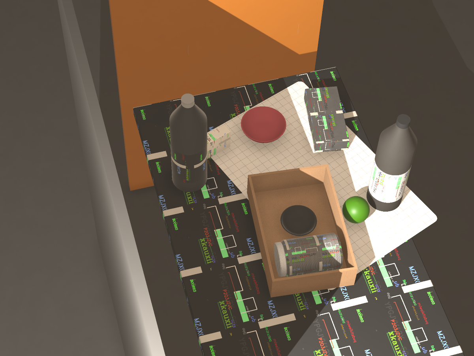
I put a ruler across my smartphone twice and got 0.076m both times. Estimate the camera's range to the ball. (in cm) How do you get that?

Real size ≈ 6.5 cm
Edge pixels: (346, 219), (365, 200)
Size in the image = √((365 - 346)² + (219 - 200)²) = 27 px
Focal length ≈ 1010 px
Distance from the camera = focal length · real size / size in the image = 1010 · 6.5 / 27 = 243.1 cm
